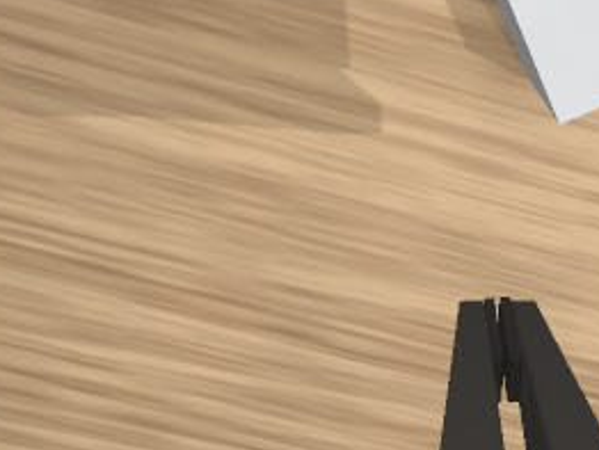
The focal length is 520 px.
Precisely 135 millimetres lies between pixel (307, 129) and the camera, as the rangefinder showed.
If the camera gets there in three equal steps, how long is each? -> 45 millimetres.
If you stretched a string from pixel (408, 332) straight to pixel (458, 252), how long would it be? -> 30 millimetres.
